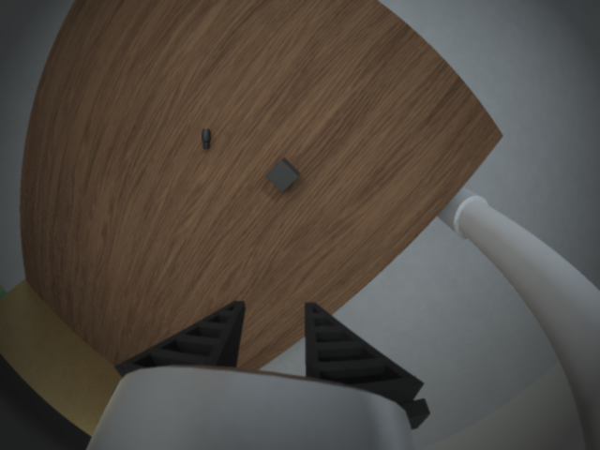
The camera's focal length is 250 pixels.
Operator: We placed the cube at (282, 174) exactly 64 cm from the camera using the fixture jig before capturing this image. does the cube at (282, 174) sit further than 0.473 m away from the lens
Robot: Yes
